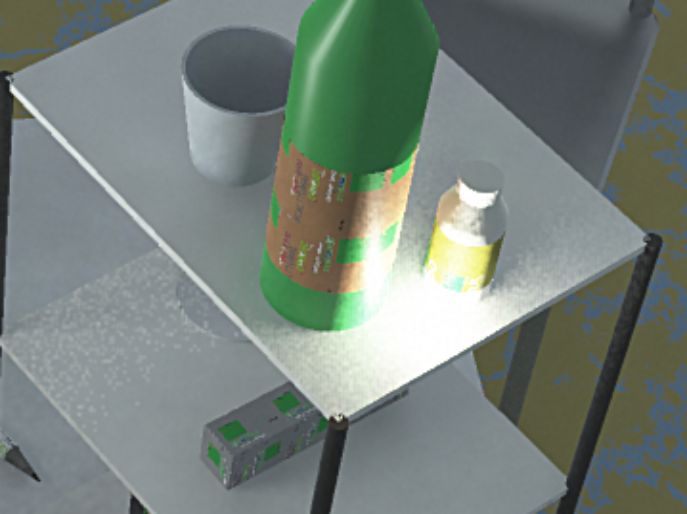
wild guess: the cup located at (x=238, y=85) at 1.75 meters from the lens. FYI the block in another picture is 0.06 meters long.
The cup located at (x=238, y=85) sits 1.88 meters from the camera.
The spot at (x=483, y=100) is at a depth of 1.96 meters.
